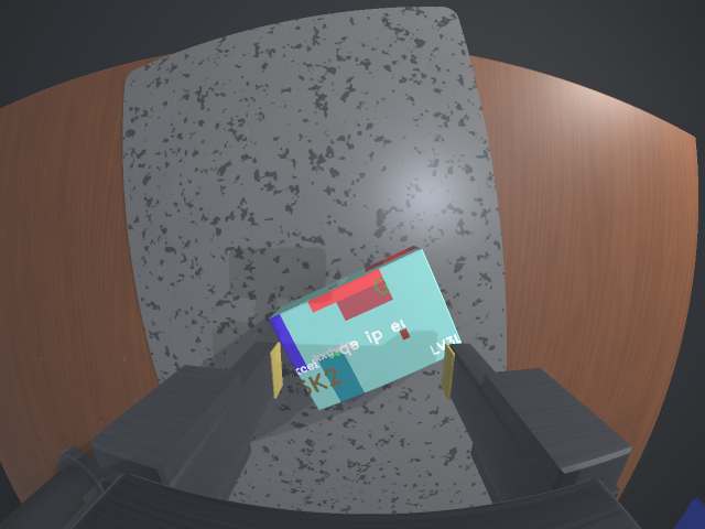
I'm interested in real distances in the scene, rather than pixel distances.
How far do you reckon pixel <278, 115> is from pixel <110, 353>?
~25.8 centimeters.
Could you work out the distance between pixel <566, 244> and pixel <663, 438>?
~183.1 centimeters.
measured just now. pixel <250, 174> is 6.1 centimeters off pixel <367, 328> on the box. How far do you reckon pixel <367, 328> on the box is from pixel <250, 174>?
6.1 centimeters.
